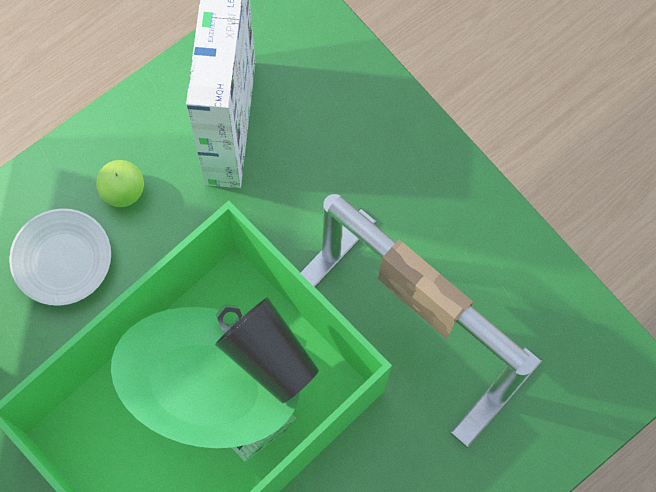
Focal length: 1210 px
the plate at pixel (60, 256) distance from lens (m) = 1.71
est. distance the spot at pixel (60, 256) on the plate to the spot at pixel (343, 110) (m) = 0.46
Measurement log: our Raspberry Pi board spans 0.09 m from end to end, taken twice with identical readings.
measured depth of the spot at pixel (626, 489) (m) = 2.55
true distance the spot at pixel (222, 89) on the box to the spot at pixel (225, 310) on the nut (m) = 0.3
